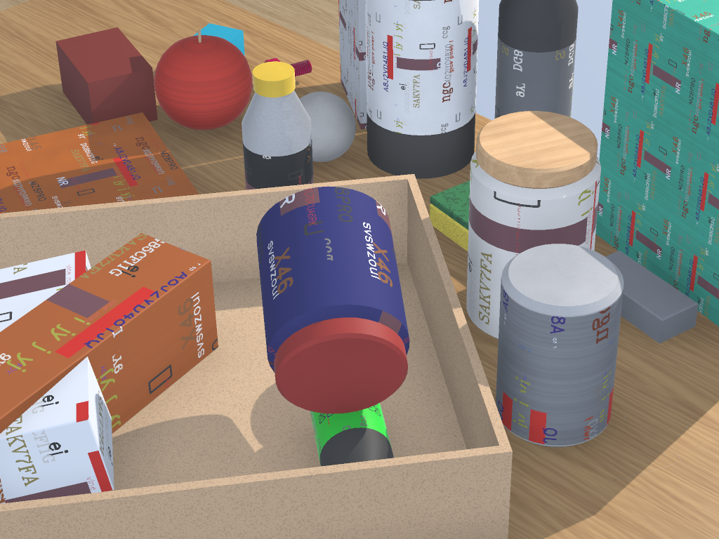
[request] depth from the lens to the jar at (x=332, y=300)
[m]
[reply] 0.892
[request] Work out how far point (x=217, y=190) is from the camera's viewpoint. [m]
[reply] 1.238
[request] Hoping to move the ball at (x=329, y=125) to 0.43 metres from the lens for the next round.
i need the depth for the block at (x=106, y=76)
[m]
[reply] 1.293
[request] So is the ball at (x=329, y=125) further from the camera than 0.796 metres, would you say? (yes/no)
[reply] yes
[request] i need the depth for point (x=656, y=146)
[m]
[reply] 1.077
